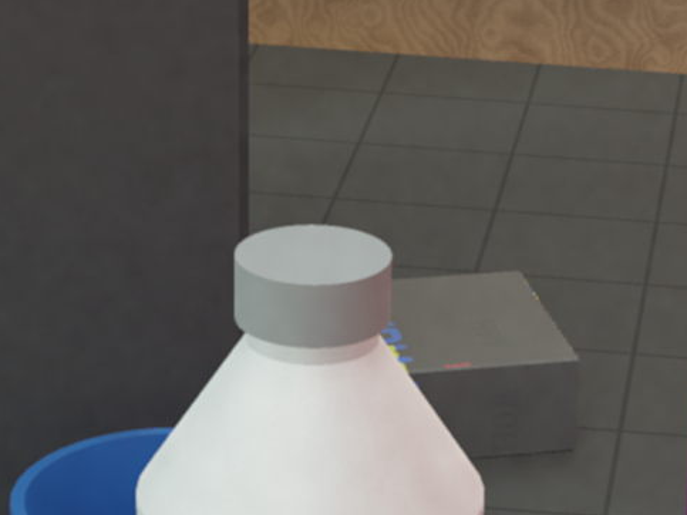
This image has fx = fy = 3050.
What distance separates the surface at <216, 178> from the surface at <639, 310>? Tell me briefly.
The distance from the surface at <216, 178> to the surface at <639, 310> is 271 millimetres.
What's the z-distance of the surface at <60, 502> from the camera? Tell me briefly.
The z-distance from the camera to the surface at <60, 502> is 704 millimetres.
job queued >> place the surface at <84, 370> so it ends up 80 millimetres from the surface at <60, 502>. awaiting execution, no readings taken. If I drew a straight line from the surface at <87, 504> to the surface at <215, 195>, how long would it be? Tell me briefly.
Measured in 3D, the distance from the surface at <87, 504> to the surface at <215, 195> is 85 millimetres.
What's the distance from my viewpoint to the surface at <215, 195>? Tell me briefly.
The z-distance from the camera to the surface at <215, 195> is 745 millimetres.
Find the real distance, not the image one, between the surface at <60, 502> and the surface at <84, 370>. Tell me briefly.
Between the surface at <60, 502> and the surface at <84, 370>, the distance is 49 millimetres.
